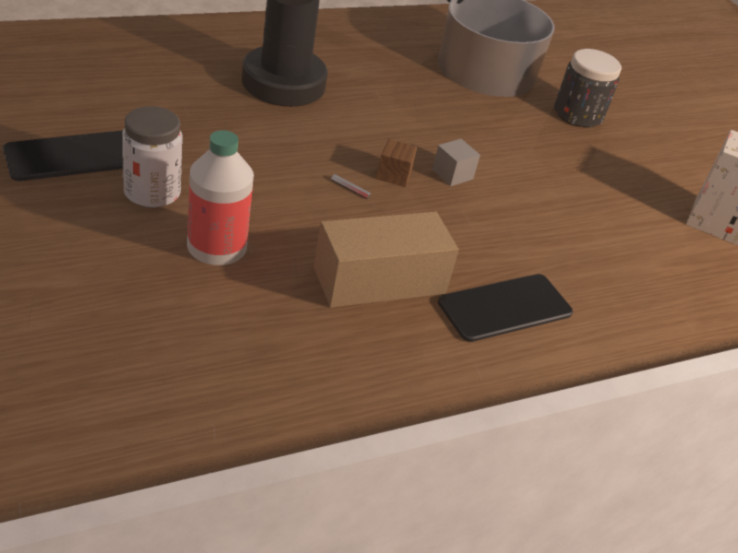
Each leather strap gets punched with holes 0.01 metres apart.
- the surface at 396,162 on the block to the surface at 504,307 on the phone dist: 0.26 metres
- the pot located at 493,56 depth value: 1.4 metres
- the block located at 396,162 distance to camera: 1.2 metres
